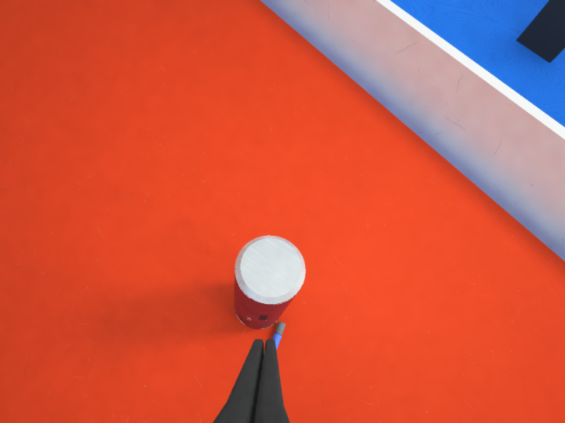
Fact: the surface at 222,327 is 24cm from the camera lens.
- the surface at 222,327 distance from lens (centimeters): 24
